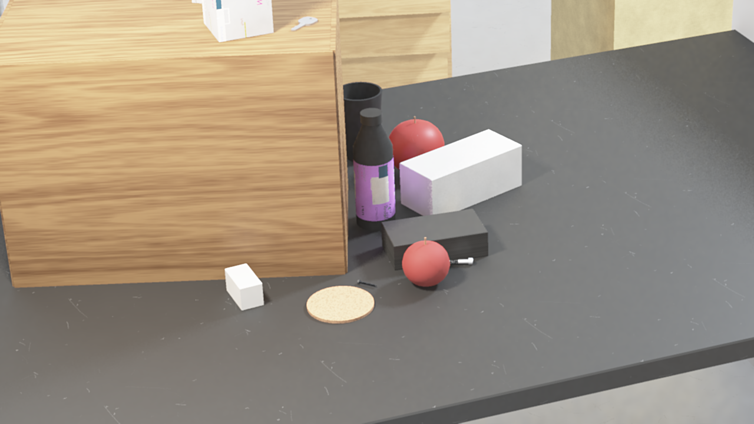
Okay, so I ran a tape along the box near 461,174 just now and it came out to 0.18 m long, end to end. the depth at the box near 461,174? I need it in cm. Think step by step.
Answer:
Physical size ≈ 18.0 cm (from the question)
Opposite edges: (401, 197), (521, 152)
Size in the image = √((521 - 401)² + (197 - 152)²) = 128 px
Focal length ≈ 1710 px
Depth = focal length · physical size / size in the image = 1710 · 18.0 / 128 = 240.5 cm
